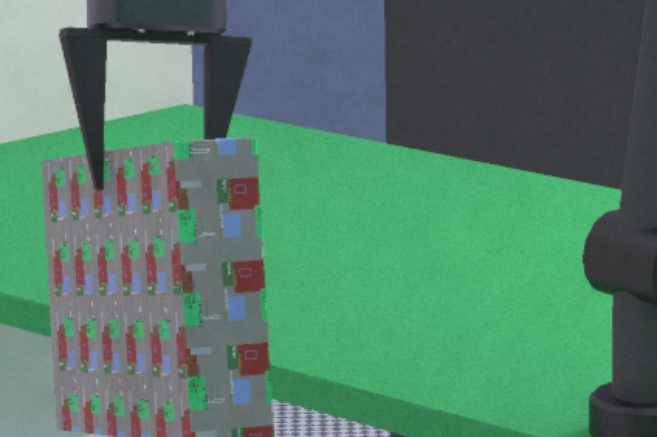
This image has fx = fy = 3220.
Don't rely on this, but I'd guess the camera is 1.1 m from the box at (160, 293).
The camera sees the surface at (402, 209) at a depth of 3.2 m.
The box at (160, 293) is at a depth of 2 m.
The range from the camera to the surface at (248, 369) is 2 m.
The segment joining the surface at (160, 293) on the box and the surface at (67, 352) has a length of 0.2 m.
